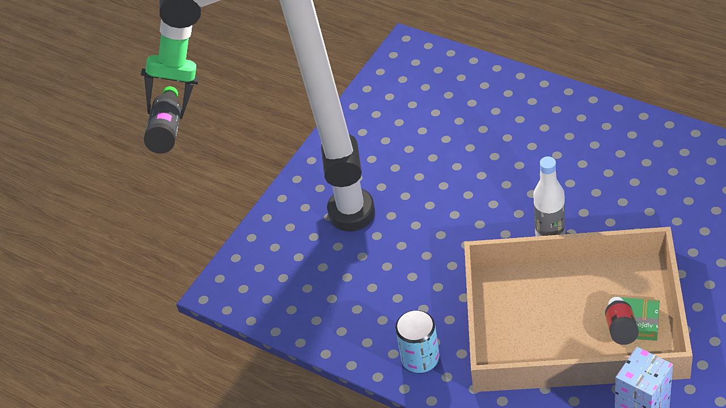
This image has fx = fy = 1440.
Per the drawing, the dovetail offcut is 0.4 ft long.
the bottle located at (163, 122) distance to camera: 8.7 ft
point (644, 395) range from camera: 7.9 ft
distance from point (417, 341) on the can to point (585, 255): 1.4 ft
